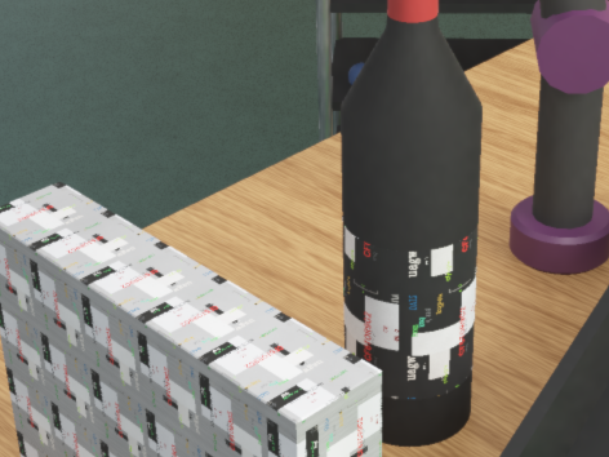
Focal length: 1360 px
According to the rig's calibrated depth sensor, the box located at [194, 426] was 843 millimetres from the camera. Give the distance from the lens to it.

843 millimetres

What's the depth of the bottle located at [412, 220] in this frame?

976 millimetres

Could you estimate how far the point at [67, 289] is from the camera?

903 millimetres

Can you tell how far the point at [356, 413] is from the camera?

791 millimetres

